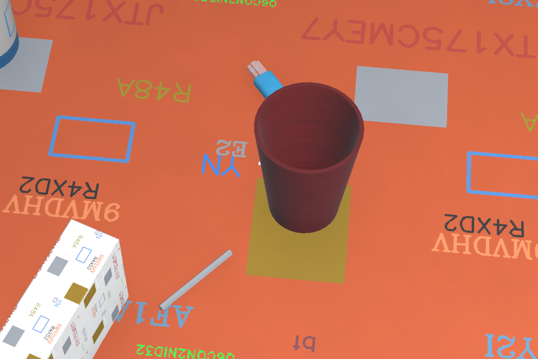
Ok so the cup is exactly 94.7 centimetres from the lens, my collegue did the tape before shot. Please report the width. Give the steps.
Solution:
Distance from the camera ≈ 94.7 cm (given)
Opposite edges: (255, 139), (350, 172)
Size in pixels = sqrt((350 - 255)^2 + (172 - 139)^2) = 101 px
Focal length ≈ 1310 px
True size = distance from the camera * size in pixels / focal length = 94.7 * 101 / 1310 = 7.3 cm
